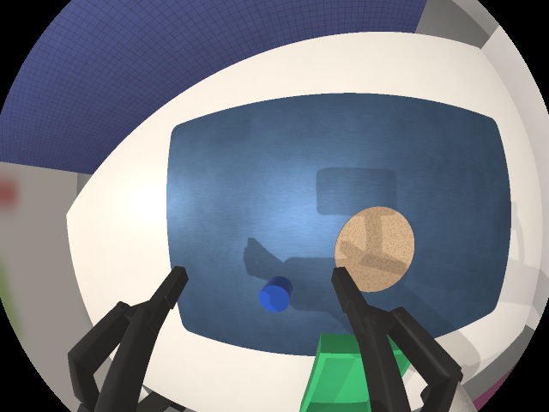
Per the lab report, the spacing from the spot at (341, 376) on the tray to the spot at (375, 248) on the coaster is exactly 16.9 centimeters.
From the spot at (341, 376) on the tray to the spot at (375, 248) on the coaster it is 16.9 centimeters.
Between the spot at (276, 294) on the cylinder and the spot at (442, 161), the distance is 20.9 centimeters.
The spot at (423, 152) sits 13 centimeters from the camera.
